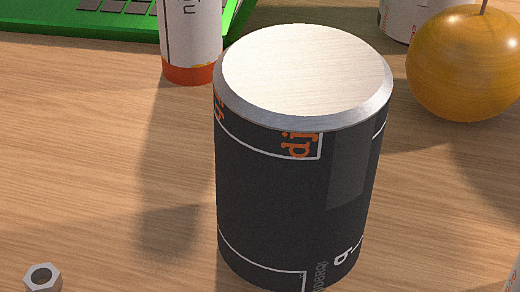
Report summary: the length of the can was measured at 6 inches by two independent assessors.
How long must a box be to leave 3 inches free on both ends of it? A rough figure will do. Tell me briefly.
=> That would be 12 inches.
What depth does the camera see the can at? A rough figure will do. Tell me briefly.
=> 12 inches from the camera.
